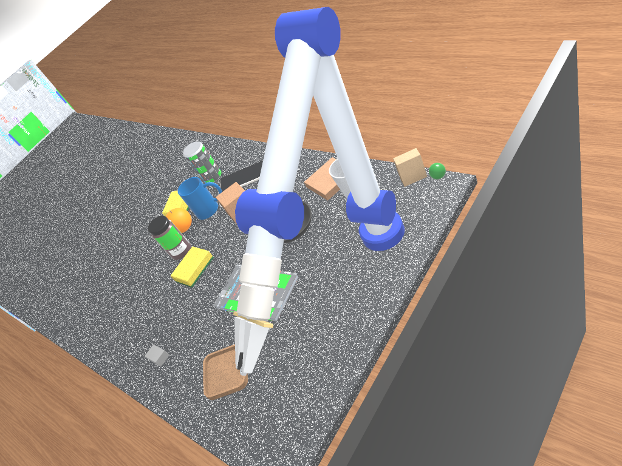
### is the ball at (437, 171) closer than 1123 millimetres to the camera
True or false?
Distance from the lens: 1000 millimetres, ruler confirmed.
true

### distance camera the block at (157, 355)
approximately 981 millimetres

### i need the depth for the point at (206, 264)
approximately 1108 millimetres

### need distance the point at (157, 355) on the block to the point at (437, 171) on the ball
approximately 614 millimetres

